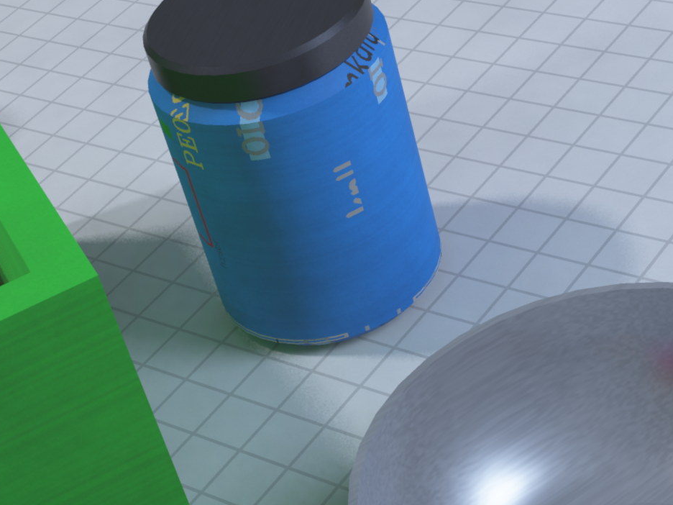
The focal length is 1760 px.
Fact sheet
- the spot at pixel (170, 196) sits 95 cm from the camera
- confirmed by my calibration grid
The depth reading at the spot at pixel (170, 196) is 95 cm.
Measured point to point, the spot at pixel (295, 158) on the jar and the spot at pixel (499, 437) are 15 cm apart.
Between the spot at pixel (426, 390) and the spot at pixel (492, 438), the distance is 4 cm.
